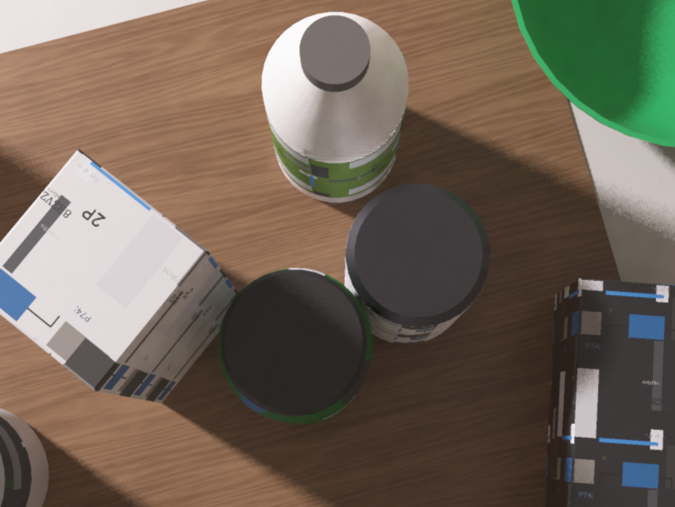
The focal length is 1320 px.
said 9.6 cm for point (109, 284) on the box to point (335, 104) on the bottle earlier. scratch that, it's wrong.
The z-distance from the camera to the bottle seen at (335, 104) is 57.9 cm.
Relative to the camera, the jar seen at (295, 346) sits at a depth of 57.6 cm.
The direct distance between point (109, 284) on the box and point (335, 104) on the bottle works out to 13 cm.
